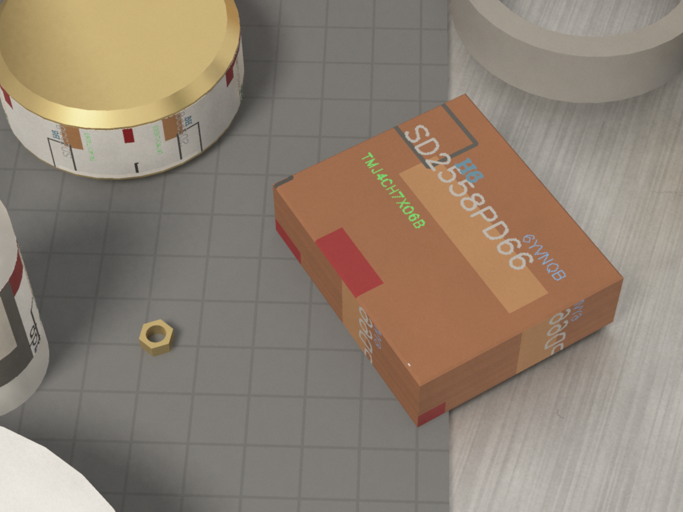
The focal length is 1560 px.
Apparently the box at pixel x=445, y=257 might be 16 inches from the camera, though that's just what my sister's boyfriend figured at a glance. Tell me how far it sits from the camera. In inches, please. 18.9
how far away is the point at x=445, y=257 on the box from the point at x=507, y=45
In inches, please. 4
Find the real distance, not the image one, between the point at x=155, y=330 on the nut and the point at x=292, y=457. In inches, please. 2.4
